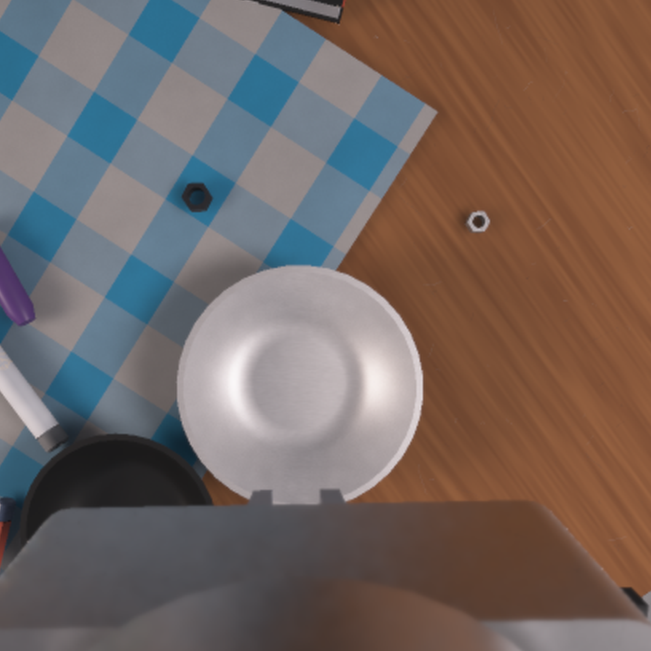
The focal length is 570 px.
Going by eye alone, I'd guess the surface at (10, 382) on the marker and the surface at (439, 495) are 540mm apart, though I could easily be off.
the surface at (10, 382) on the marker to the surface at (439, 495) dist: 223mm
